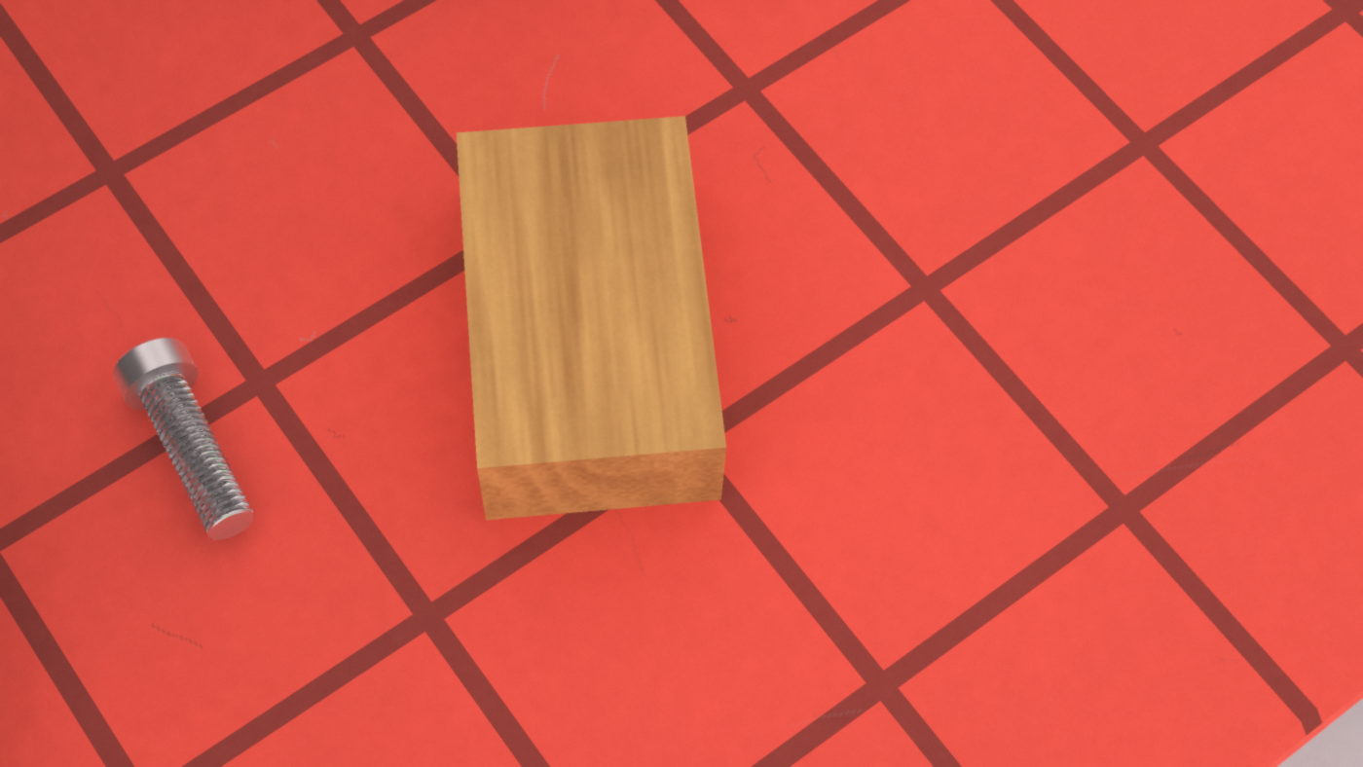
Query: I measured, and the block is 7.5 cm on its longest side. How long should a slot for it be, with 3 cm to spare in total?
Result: 10.5 cm
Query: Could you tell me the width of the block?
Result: About 4.4 cm
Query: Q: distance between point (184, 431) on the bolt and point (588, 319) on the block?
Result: About 7.7 cm
